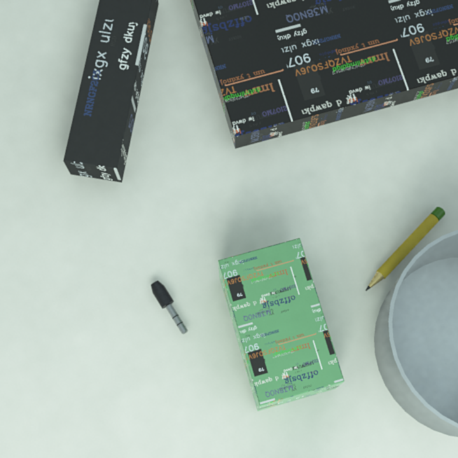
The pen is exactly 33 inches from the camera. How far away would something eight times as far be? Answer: 264 inches
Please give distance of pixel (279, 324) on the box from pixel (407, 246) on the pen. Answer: about 6.2 inches
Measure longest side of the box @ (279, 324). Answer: about 5.1 inches
